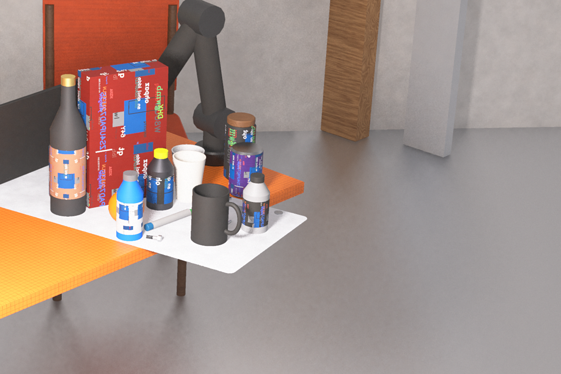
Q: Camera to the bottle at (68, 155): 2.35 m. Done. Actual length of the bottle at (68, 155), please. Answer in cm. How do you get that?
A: Distance = 235.0 cm (as stated)
Edges: (68, 74), (68, 216)
Apparent size = 216 - 74 = 142 px
Focal length ≈ 1410 px
Physical size = distance * apparent size / focal length = 235.0 * 142 / 1410 = 23.7 cm
